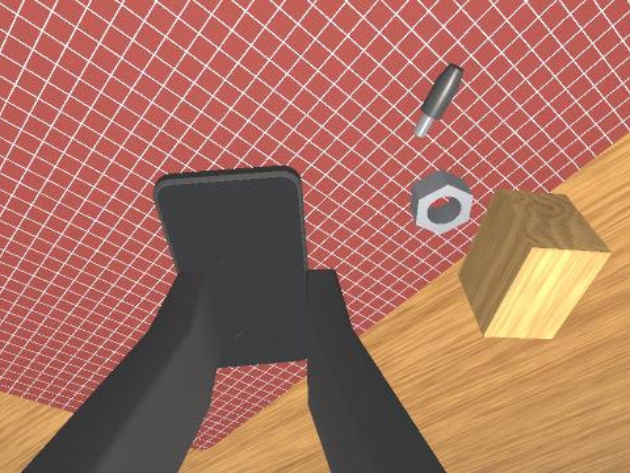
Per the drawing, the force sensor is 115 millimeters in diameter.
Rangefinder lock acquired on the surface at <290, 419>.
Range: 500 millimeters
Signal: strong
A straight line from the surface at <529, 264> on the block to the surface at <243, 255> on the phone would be 180 millimeters long.
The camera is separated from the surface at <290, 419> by 500 millimeters.
